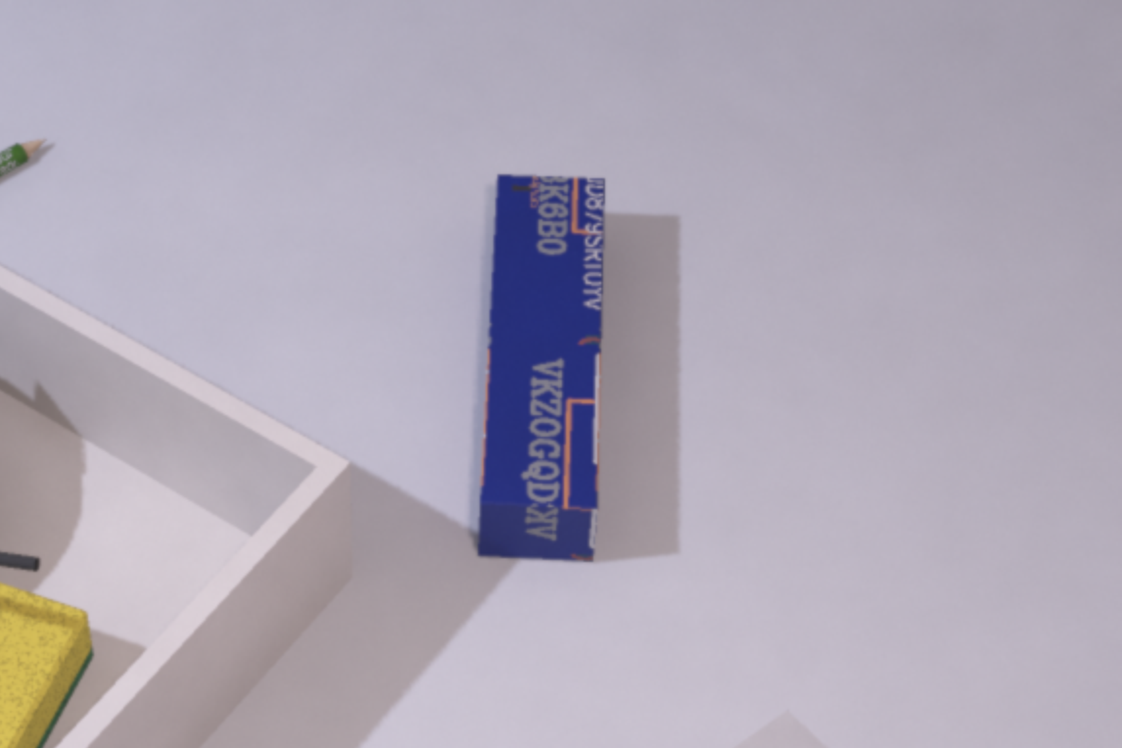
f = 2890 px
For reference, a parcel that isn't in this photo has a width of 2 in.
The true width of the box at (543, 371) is 2 in.
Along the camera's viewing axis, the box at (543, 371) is 47 in out.
